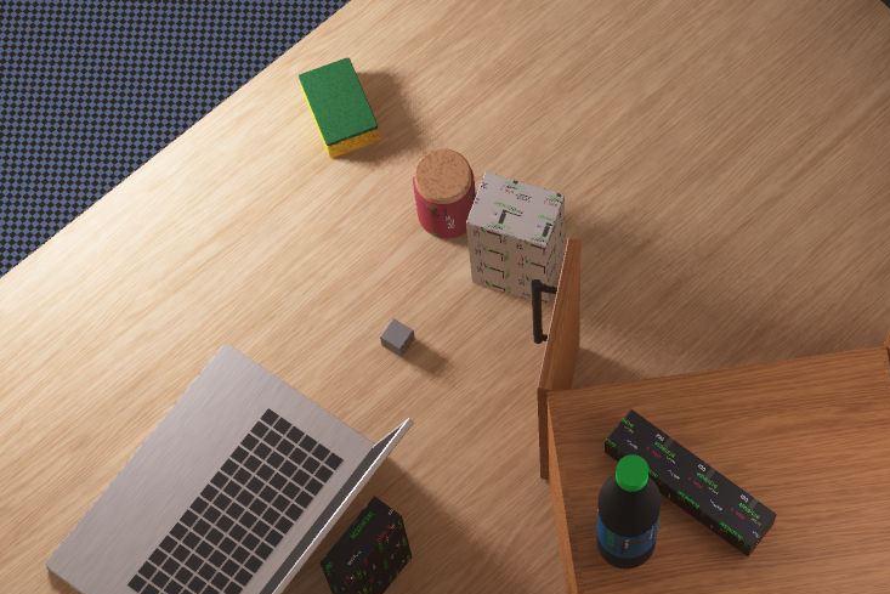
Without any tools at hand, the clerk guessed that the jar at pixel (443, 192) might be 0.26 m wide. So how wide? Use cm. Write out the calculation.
Distance ≈ 255.4 cm
Endpoints: (416, 197), (473, 189)
Size in pixels = √((473 − 416)² + (197 − 189)²) = 58 px
Focal length ≈ 2170 px
Physical size = distance × size in pixels ÷ focal length = 255.4 × 58 ÷ 2170 = 6.8 cm
